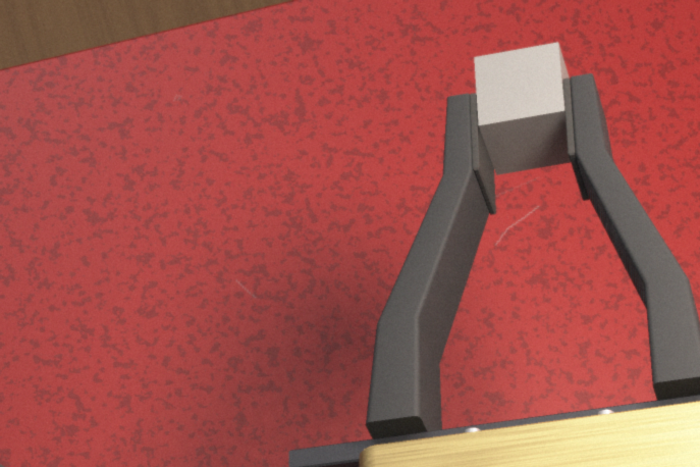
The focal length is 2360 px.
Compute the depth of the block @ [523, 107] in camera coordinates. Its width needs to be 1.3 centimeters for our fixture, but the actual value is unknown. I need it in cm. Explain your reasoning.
Real size ≈ 2.4 cm
Endpoints: (478, 117), (563, 102)
Apparent size = sqrt((563 - 478)^2 + (117 - 102)^2) = 86 px
Distance from the camera = focal length * real size / apparent size = 2360 * 2.4 / 86 = 65.9 cm
